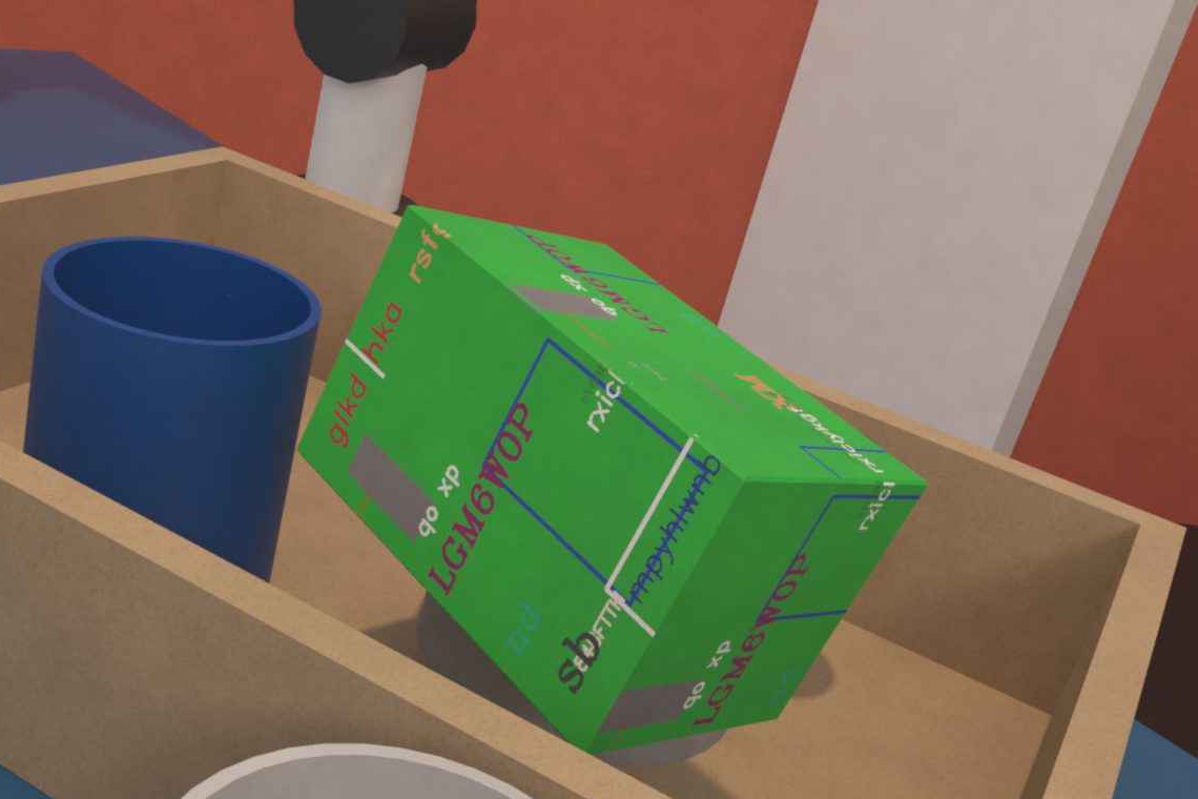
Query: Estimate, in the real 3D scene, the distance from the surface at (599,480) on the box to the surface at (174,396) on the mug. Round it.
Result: I get 0.13 m.
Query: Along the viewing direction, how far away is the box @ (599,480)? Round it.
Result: The camera is 0.31 m from the box @ (599,480).
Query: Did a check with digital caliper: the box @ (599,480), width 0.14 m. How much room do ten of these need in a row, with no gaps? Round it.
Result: That comes to 1.4 m.
